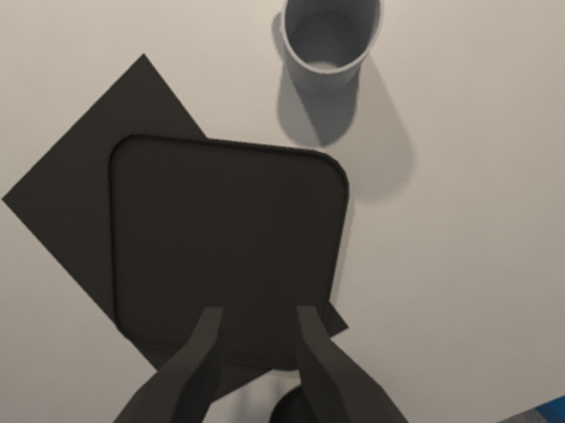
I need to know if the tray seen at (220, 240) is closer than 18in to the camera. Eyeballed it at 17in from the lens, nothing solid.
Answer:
Yes
